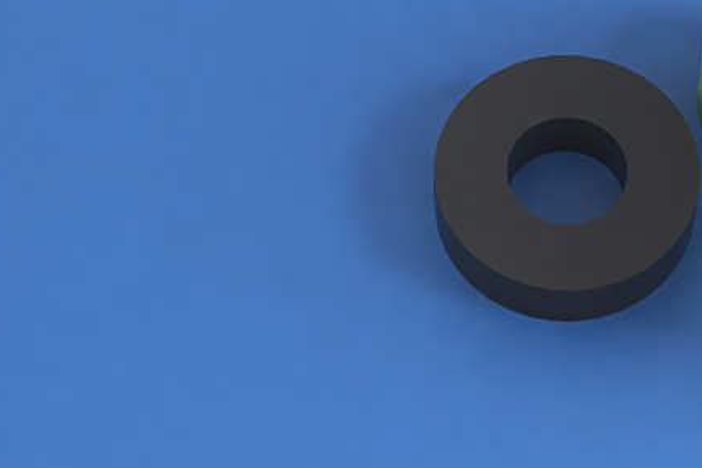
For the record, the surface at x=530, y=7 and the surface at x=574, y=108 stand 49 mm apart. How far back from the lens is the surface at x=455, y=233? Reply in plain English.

The depth is 790 mm.

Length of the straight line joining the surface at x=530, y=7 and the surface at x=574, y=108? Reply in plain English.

49 mm, going by the figure you gave.

